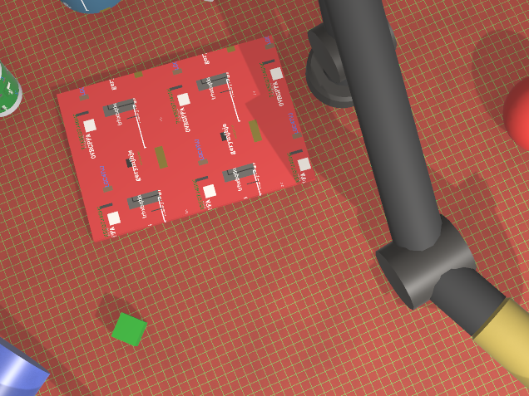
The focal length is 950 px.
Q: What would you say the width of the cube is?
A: 27 millimetres.
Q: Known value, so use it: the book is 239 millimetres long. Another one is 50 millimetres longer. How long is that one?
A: 289 millimetres.
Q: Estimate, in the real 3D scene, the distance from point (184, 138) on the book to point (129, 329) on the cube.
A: 207 millimetres.
